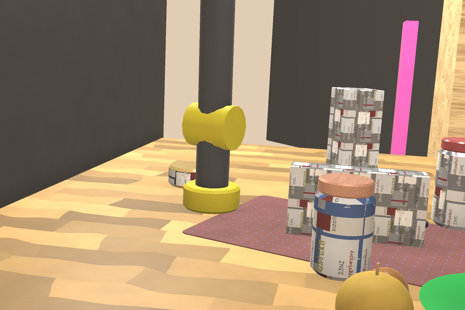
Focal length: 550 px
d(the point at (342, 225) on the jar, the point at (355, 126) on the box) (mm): 426
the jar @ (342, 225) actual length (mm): 114
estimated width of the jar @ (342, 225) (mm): 62
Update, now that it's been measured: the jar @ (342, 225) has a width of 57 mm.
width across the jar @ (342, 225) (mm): 57
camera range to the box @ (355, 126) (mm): 875
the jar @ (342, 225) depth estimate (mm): 513
